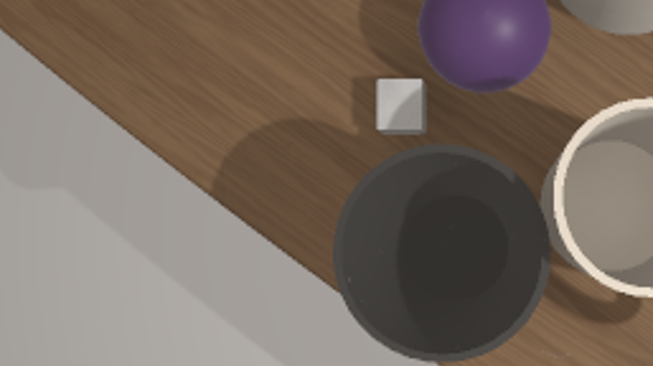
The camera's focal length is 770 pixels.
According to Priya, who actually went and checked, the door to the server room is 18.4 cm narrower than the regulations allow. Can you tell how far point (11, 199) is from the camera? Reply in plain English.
That's 137.6 cm.
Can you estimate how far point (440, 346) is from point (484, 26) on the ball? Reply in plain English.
Somewhere around 12.4 cm.
